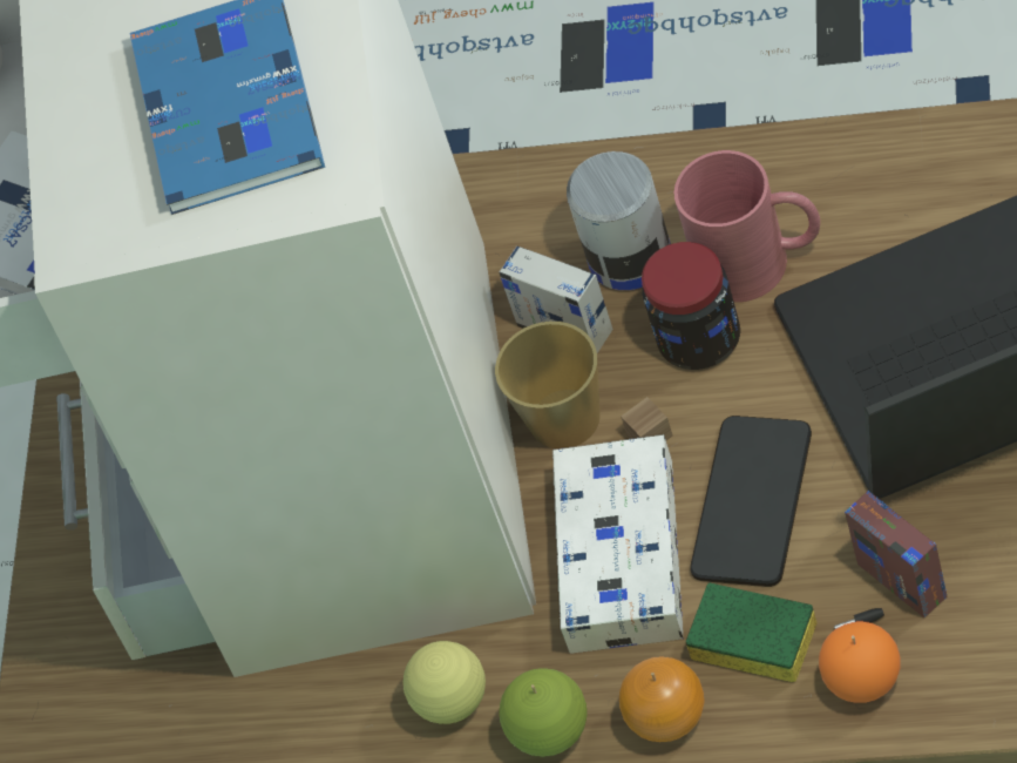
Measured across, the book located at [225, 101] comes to 0.12m.
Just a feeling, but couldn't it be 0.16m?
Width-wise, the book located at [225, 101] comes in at 0.12m.
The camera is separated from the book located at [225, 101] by 2.82m.
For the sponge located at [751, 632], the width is 0.06m.
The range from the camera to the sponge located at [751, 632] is 3.1m.
